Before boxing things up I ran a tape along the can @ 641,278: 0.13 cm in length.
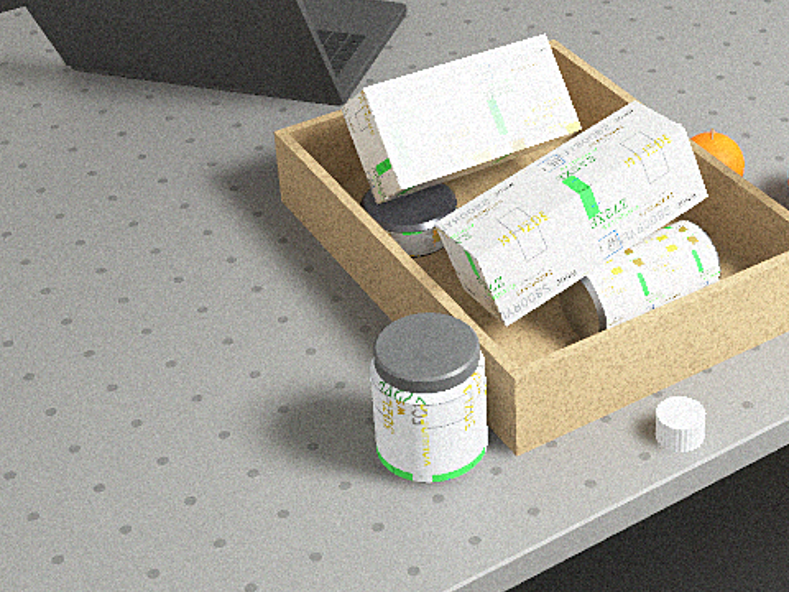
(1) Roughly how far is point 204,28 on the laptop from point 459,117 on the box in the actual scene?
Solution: 0.3 m
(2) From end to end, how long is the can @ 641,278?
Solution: 0.13 cm can't be right. It looks like about 0.13 m.
